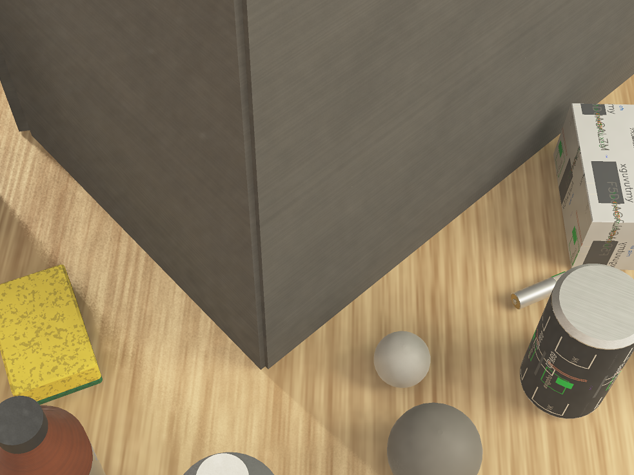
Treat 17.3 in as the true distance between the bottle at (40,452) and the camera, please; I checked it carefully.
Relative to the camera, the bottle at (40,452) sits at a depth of 17.3 in.
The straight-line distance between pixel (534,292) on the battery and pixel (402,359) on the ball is 4.2 in.
